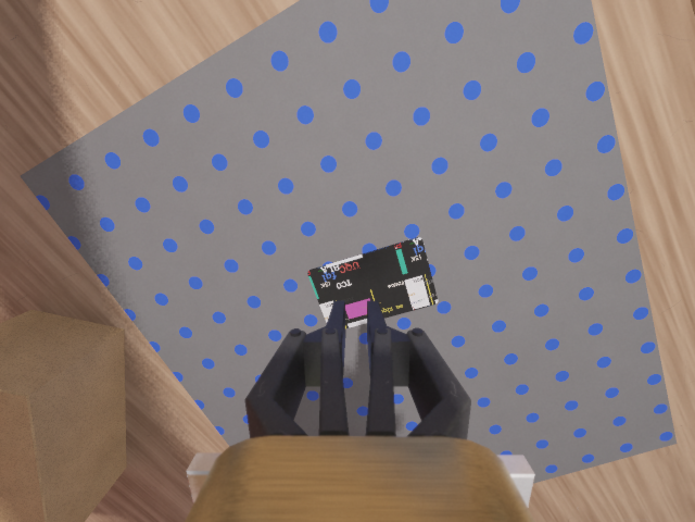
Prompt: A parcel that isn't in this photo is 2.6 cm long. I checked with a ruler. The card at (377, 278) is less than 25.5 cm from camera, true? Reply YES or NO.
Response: YES

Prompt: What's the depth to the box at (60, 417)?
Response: Along the camera's viewing axis, the box at (60, 417) is 19.2 cm out.

